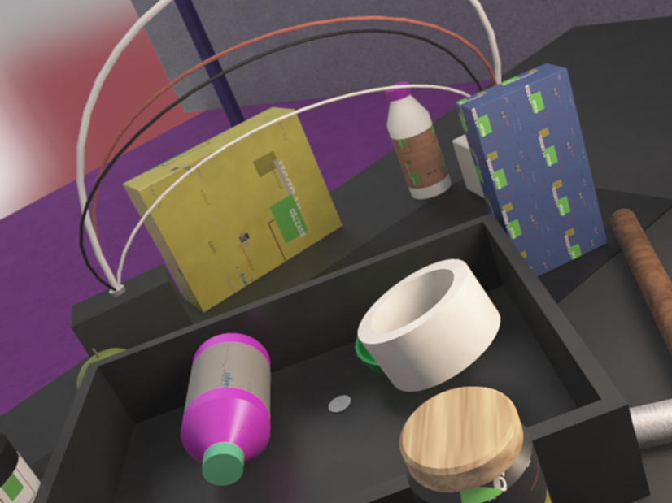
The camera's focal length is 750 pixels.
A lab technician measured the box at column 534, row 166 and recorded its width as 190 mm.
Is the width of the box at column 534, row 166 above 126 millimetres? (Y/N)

Y

